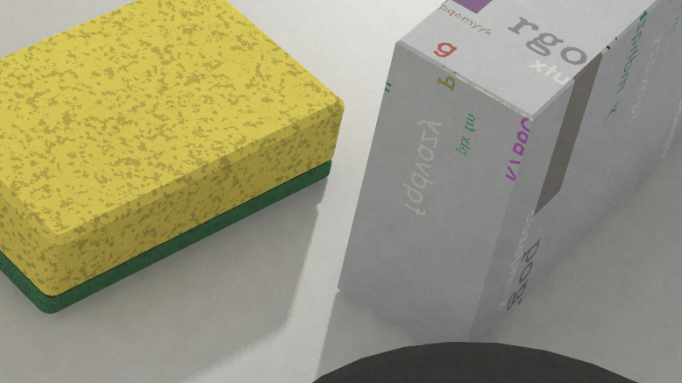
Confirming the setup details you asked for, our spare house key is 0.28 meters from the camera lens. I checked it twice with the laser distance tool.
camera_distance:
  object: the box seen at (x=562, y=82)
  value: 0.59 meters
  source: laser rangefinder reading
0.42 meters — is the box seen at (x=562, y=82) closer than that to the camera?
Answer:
nope
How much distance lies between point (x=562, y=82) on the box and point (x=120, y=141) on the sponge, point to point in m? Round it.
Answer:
0.12 meters
